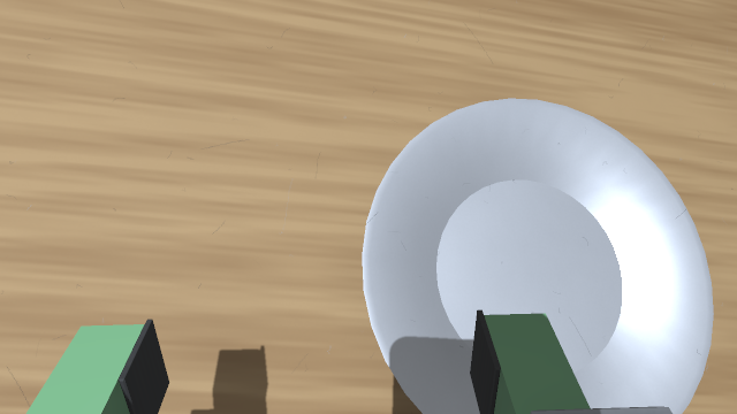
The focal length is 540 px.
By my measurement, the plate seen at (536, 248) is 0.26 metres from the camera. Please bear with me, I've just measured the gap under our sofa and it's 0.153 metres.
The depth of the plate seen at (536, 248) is 0.26 metres.
